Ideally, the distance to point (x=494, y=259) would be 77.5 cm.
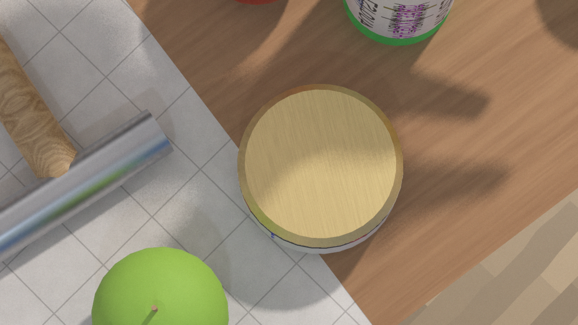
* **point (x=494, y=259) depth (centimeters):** 146.2
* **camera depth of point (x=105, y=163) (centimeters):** 81.4
